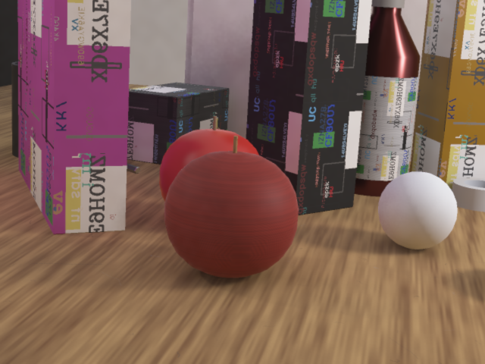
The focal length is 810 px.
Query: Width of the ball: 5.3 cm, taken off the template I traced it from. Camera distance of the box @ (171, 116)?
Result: about 78.8 cm
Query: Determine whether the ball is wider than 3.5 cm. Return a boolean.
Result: true
